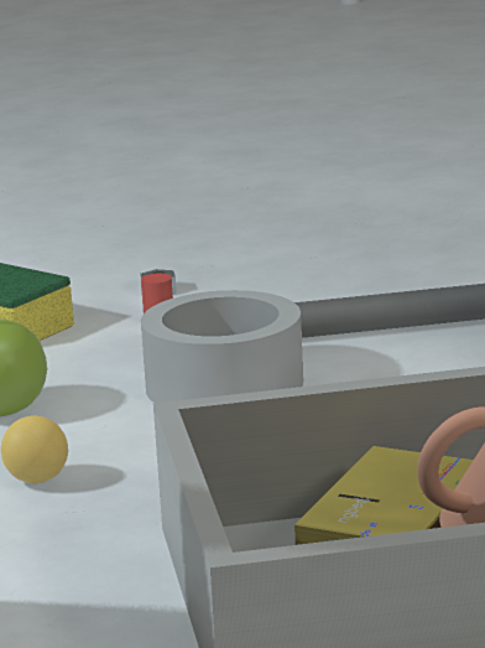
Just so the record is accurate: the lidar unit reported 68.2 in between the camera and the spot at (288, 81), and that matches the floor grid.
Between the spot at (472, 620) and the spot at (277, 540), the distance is 5.8 in.
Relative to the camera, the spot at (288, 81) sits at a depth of 68.2 in.
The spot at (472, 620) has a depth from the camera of 27.9 in.
